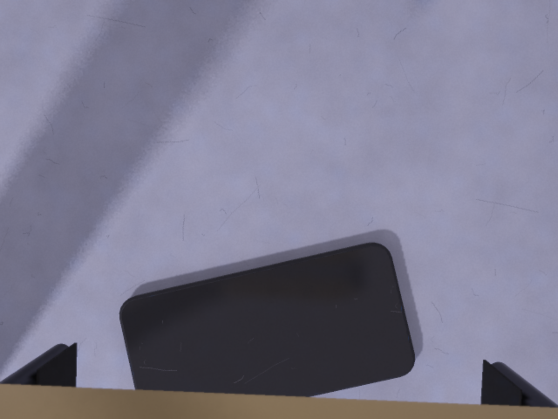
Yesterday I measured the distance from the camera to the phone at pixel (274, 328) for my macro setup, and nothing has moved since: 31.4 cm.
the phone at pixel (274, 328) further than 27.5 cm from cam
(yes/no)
Yes
